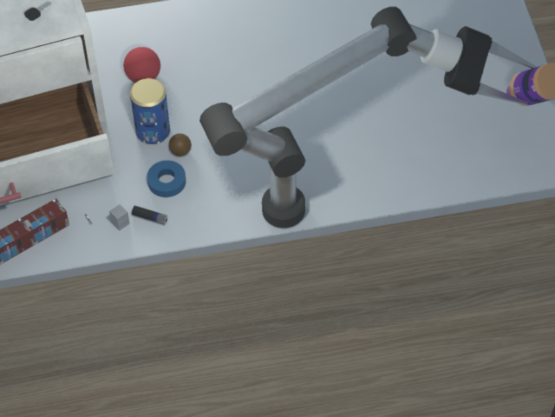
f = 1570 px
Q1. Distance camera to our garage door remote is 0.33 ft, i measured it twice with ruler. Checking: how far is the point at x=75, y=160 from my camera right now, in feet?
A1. 9

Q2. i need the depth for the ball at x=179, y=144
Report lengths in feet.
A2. 10

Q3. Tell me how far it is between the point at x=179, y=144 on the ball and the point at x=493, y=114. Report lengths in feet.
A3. 2

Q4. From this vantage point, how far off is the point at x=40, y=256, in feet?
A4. 9

